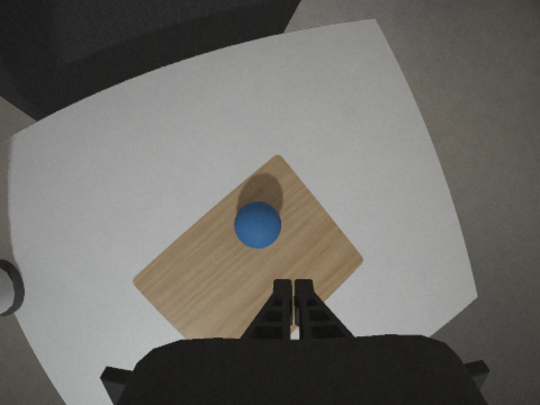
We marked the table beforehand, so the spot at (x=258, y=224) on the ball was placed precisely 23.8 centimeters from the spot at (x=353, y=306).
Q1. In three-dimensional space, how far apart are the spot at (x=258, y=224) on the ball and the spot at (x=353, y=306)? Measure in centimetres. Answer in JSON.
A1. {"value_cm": 23.8}

